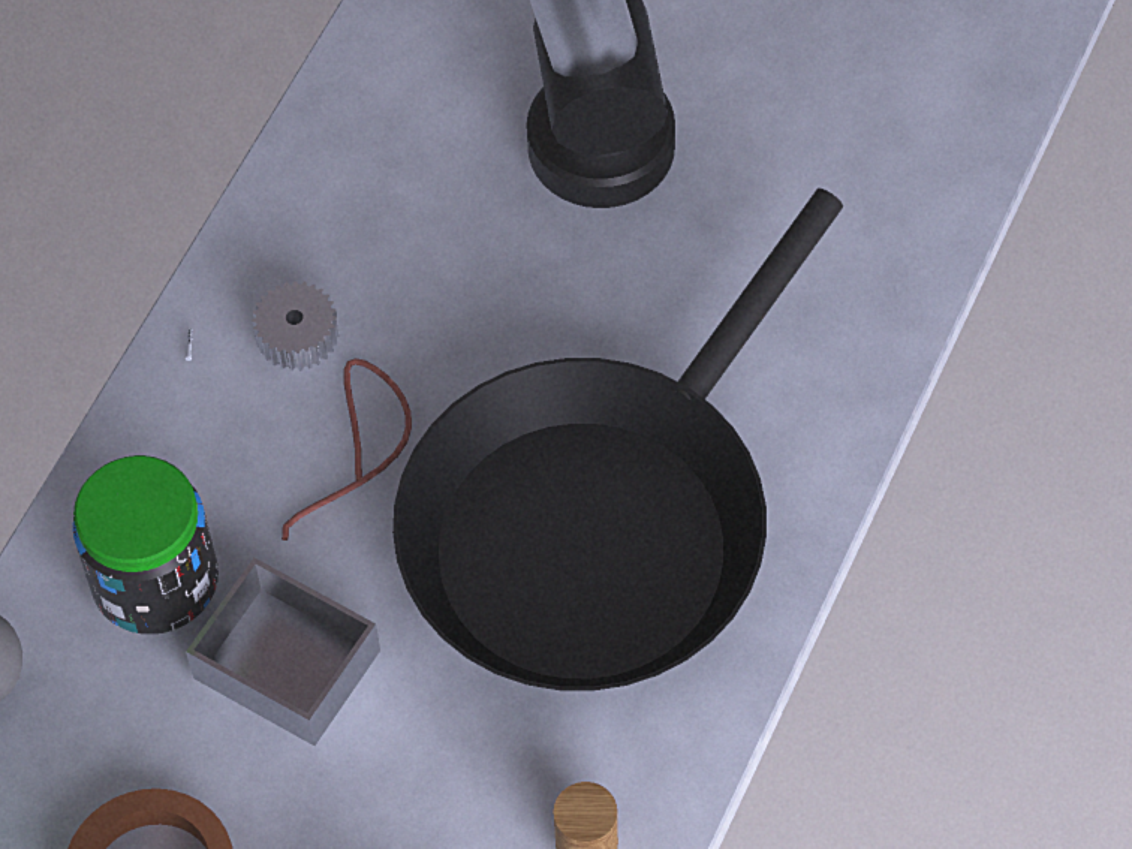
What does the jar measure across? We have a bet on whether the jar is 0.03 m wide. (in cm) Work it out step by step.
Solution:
Depth: about 205.2 cm
Edge pixels: (82, 565), (207, 523)
Size in the image = sqrt((207 - 82)^2 + (565 - 523)^2) = 132 px
Focal length: about 3290 px
True size = depth * size in the image / focal length = 205.2 * 132 / 3290 = 8.2 cm
